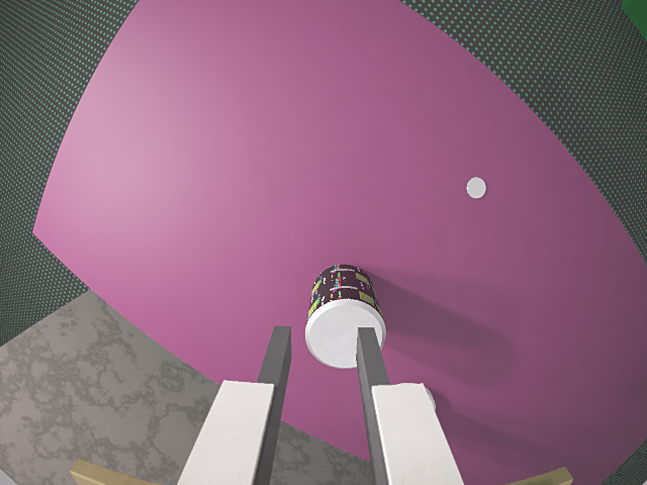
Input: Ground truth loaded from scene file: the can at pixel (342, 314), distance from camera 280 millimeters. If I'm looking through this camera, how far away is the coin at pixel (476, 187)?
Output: 354 millimeters.
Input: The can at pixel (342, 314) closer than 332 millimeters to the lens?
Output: yep
